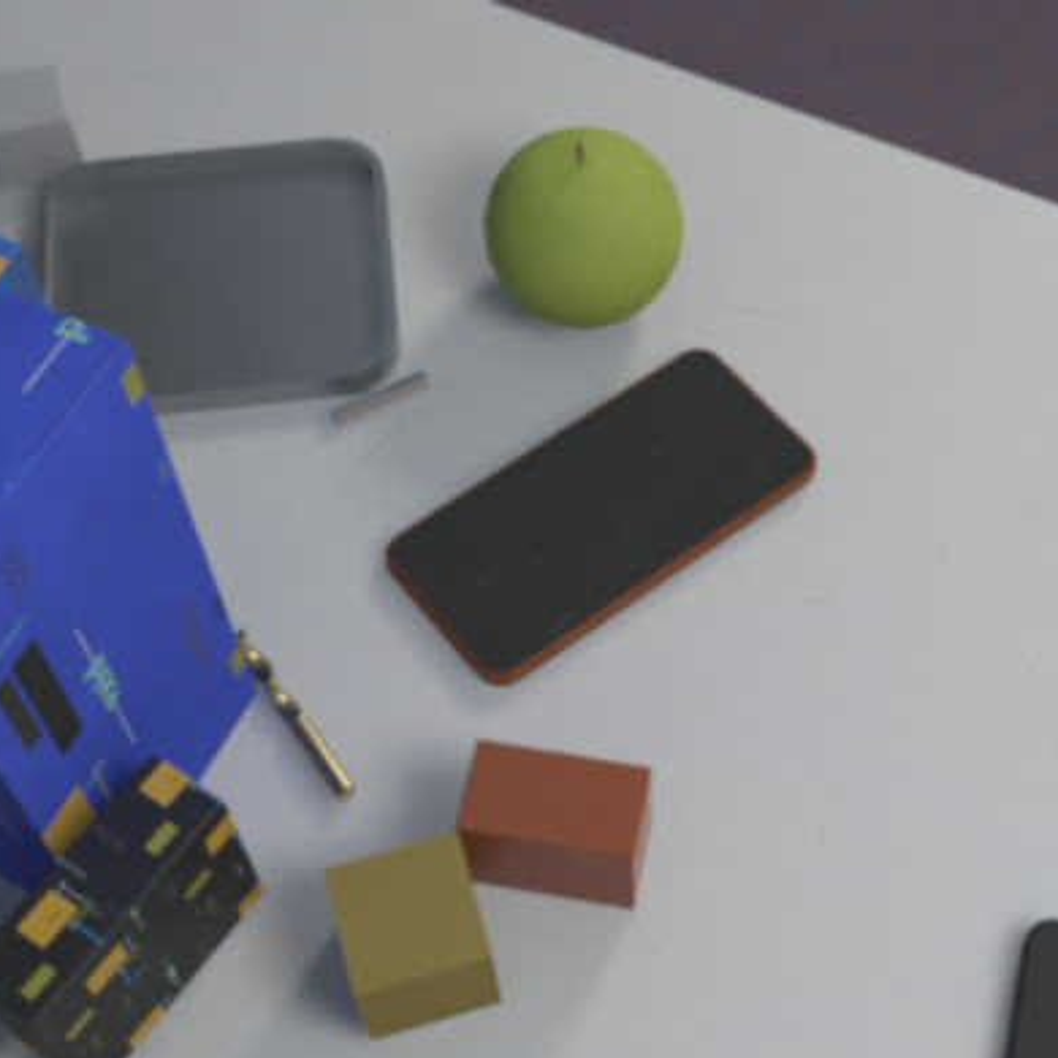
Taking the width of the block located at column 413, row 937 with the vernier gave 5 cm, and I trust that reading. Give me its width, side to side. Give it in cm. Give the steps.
Actual size = 5.0 cm (your figure)
No estimate is needed, so the answer is 5.0 cm.
